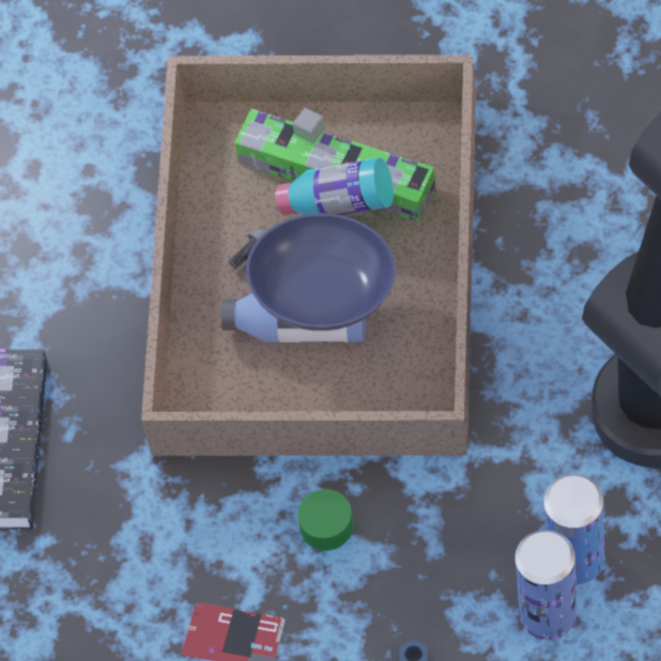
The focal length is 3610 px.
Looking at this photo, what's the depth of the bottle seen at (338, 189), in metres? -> Around 3.46m.
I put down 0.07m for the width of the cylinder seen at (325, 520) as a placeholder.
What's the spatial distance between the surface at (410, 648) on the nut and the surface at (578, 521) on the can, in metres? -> They're about 0.21m apart.
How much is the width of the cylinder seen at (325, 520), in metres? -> Around 0.05m across.
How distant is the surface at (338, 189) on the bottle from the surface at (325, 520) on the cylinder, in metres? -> Estimated: 0.33m.
